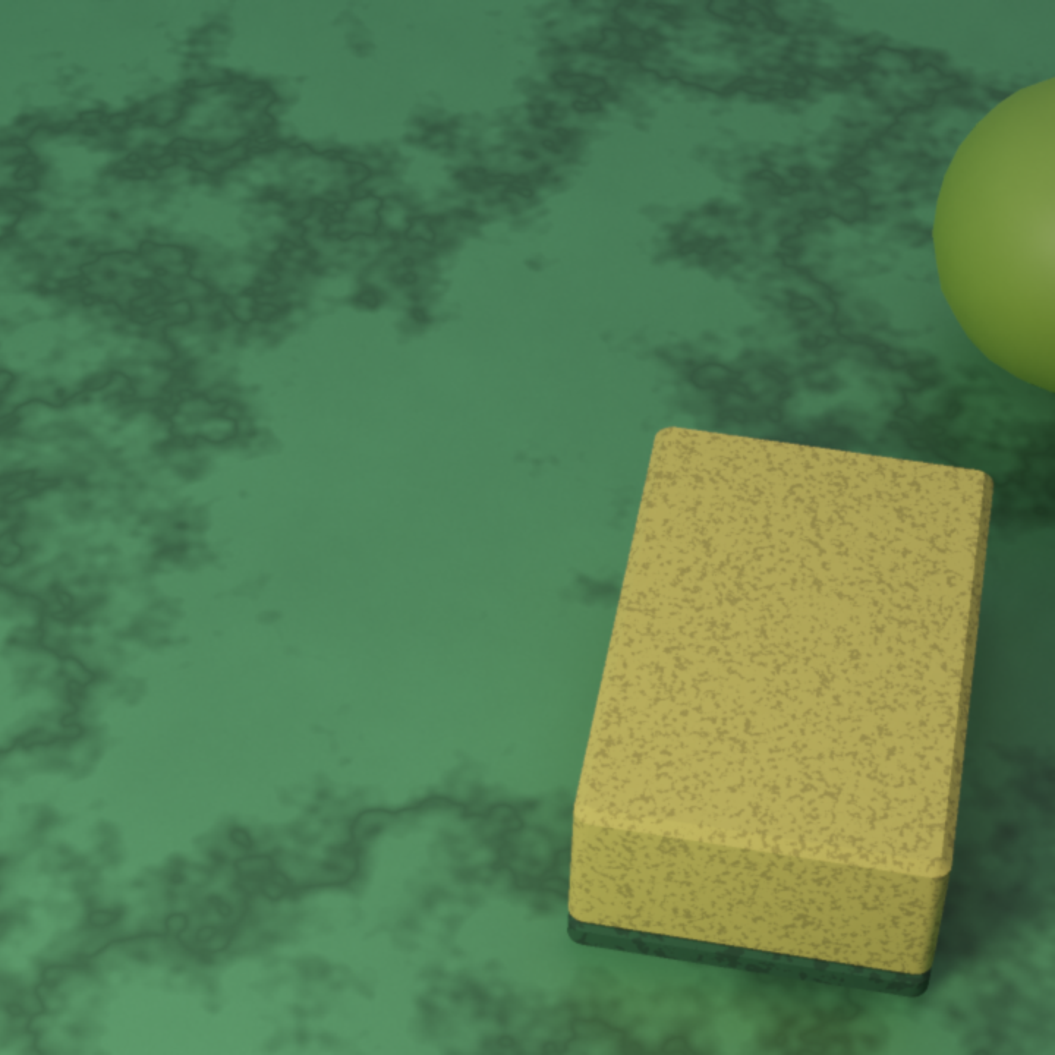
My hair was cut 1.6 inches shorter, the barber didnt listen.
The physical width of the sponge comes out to 2.6 inches.
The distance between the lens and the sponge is 22.7 inches.
